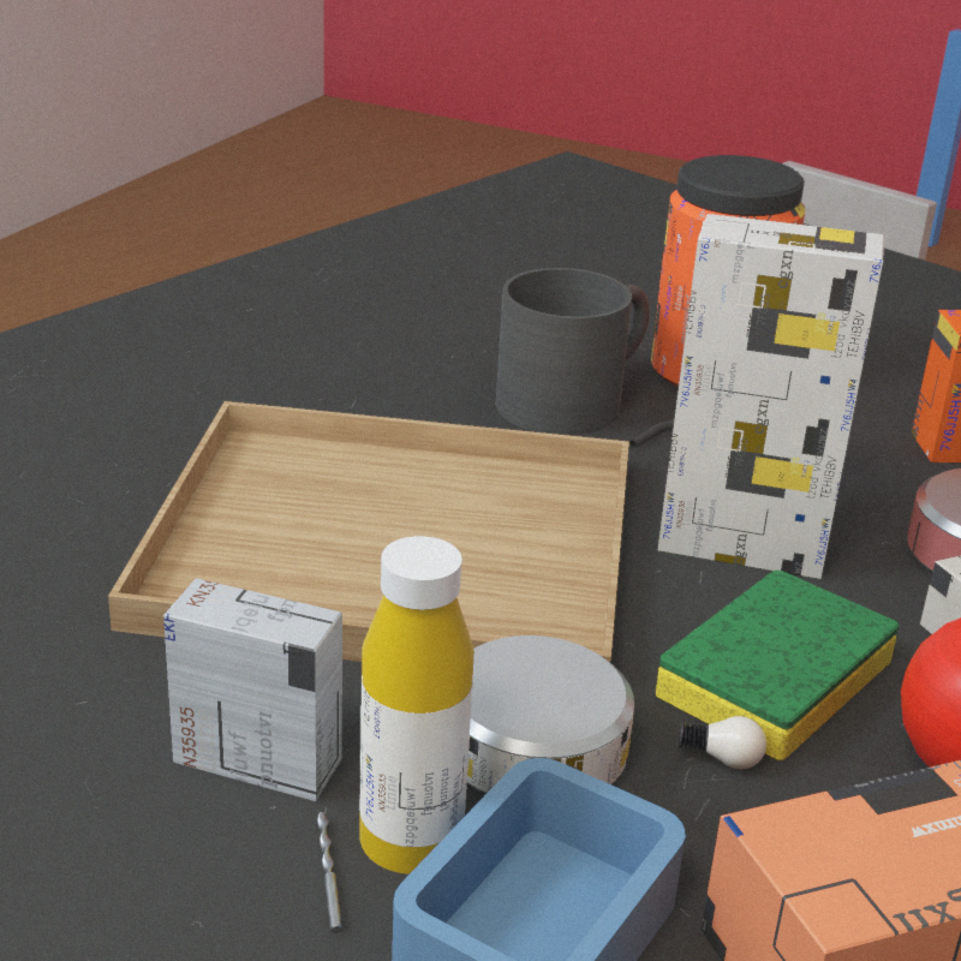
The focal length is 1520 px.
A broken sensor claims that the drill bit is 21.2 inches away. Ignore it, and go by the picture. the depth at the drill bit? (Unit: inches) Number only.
24
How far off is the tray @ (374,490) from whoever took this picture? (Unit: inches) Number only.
34.6
